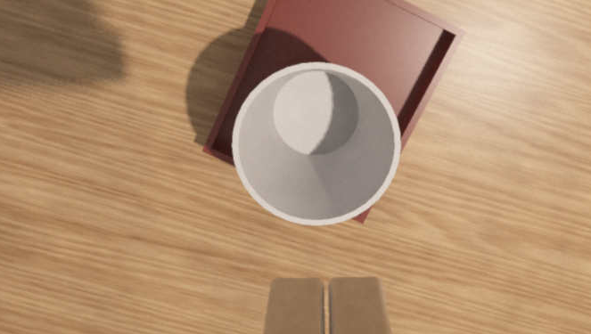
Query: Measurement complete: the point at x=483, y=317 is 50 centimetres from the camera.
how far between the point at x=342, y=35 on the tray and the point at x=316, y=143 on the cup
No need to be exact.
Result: 8 centimetres
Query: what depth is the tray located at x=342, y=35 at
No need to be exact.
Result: 44 centimetres
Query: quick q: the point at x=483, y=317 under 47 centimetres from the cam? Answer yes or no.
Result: no
